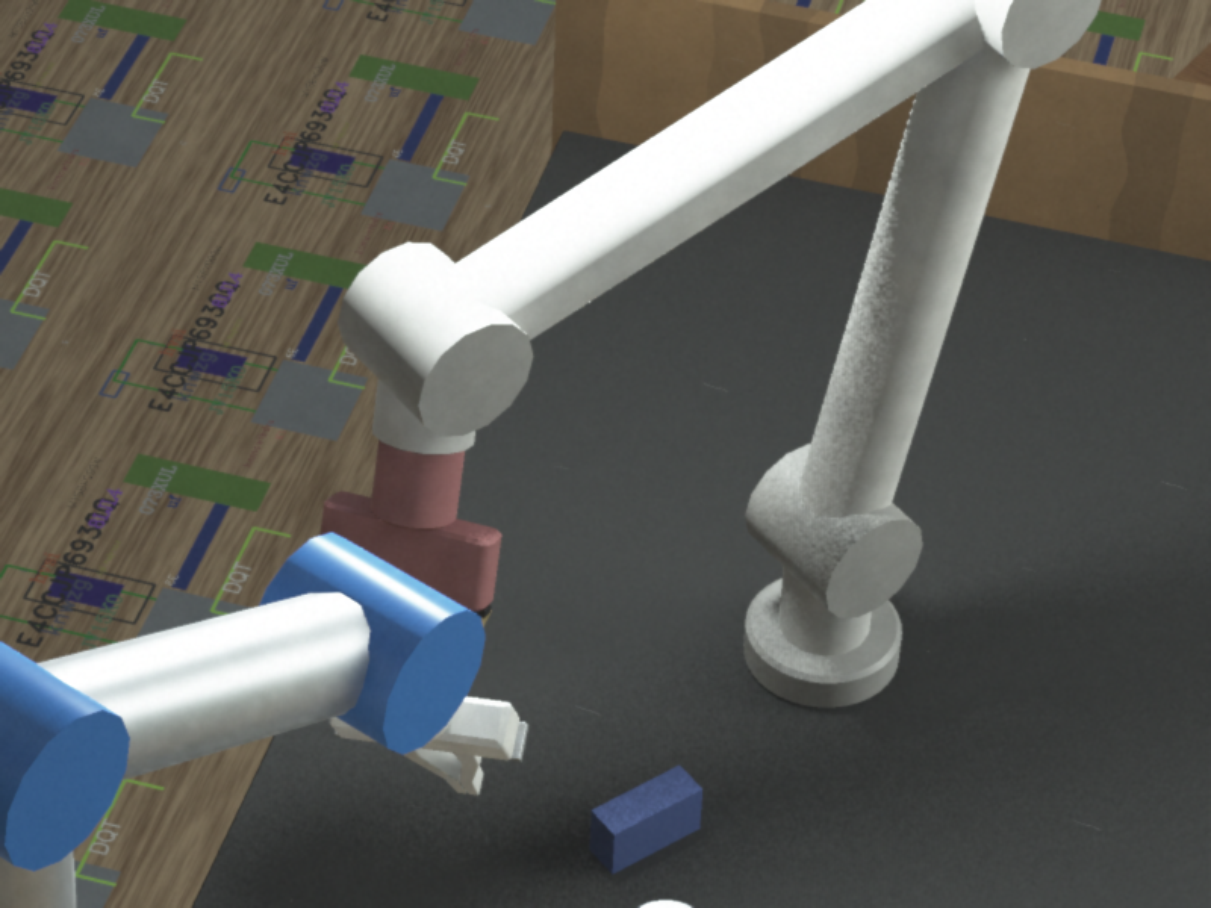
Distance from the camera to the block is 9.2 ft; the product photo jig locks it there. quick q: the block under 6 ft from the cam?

no

